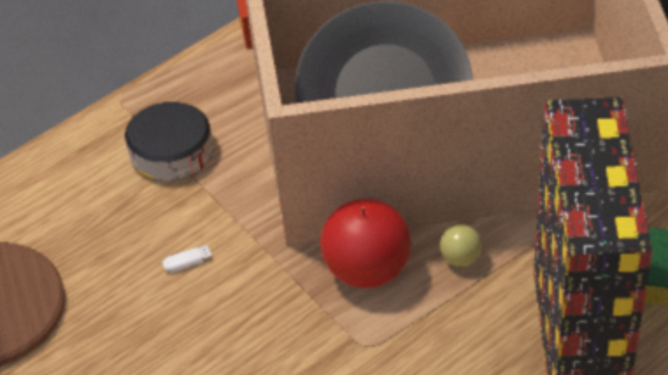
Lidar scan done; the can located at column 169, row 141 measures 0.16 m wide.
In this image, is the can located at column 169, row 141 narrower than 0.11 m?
No
